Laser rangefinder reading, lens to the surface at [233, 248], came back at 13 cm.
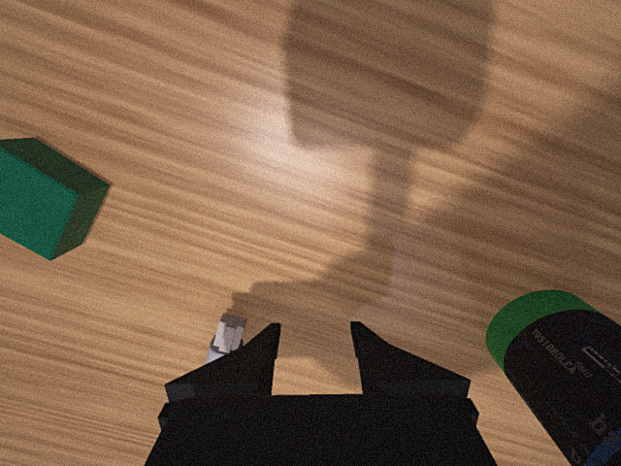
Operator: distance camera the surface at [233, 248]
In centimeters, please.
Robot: 13
